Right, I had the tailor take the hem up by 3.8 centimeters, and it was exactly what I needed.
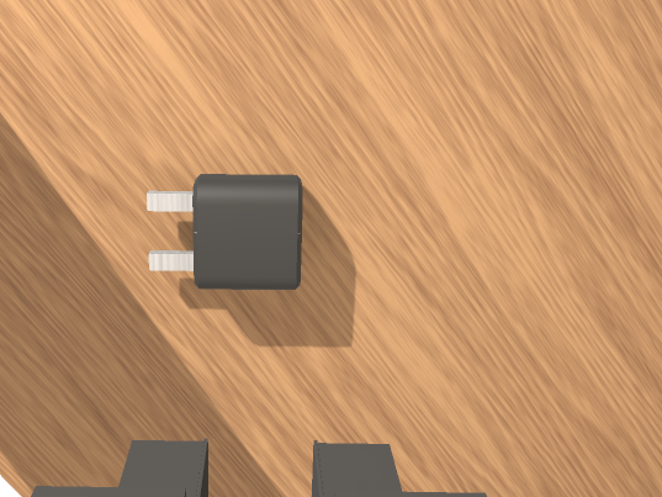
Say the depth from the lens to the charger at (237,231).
about 27.4 centimeters
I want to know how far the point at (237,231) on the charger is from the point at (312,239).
about 3.7 centimeters
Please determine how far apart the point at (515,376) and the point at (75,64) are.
about 20.3 centimeters
